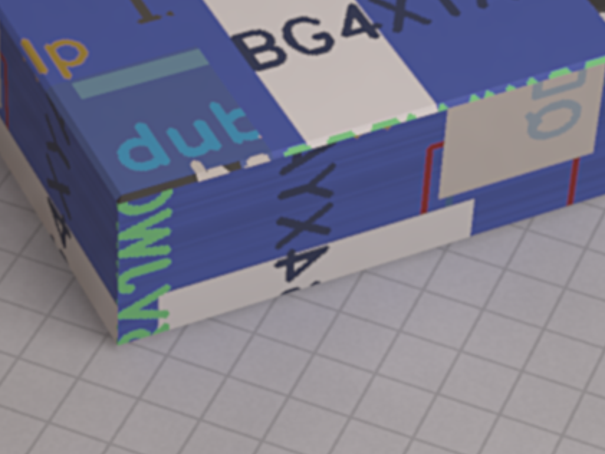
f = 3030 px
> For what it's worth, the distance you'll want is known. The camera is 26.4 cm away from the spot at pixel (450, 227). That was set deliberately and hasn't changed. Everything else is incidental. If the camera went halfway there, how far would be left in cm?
13.2 cm
